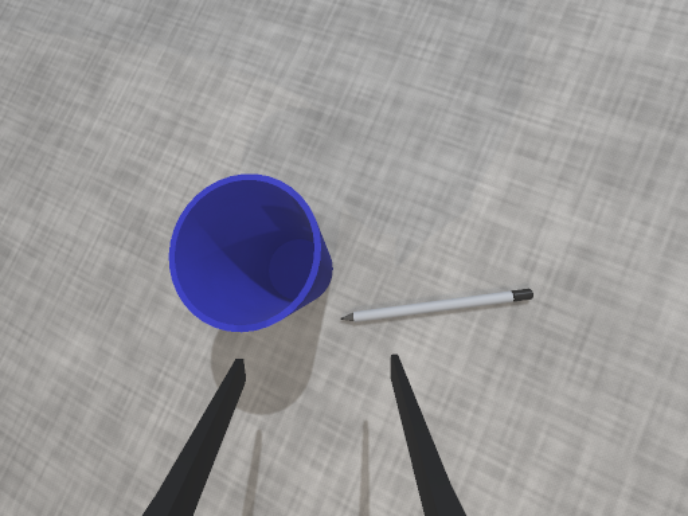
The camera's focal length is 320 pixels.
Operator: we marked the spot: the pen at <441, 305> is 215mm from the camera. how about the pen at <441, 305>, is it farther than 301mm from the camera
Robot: no
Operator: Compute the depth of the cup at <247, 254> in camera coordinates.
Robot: ~209mm
